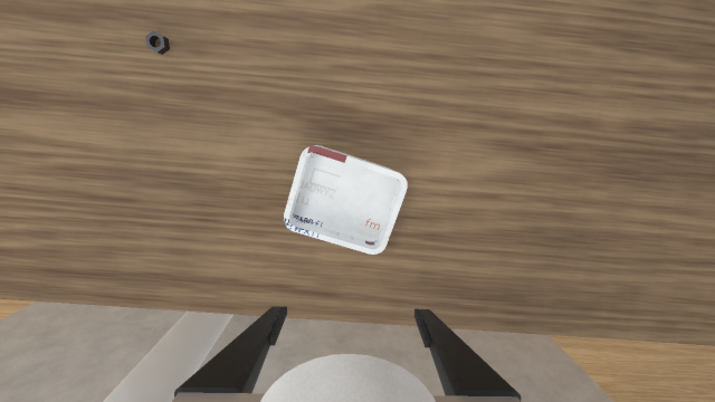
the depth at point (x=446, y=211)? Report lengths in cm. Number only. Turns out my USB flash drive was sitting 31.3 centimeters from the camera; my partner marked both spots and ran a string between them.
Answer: 32
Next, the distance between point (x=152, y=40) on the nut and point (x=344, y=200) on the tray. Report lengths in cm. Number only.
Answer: 23.6
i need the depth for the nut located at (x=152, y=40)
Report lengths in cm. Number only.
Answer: 27.3
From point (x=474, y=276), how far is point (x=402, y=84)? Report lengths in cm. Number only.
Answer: 22.8
